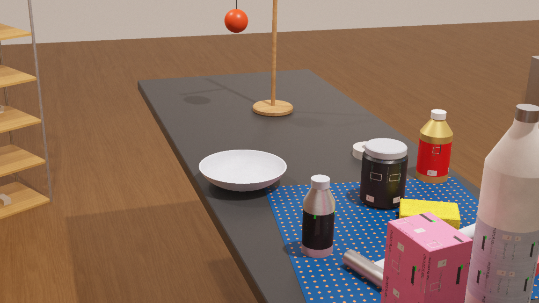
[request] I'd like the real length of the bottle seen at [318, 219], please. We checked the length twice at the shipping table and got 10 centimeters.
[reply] 10 centimeters.
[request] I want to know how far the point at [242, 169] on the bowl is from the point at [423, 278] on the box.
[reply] 47.6 centimeters.
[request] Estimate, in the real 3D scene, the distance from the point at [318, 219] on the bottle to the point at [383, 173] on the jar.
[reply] 16 centimeters.
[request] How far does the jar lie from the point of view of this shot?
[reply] 94.2 centimeters.
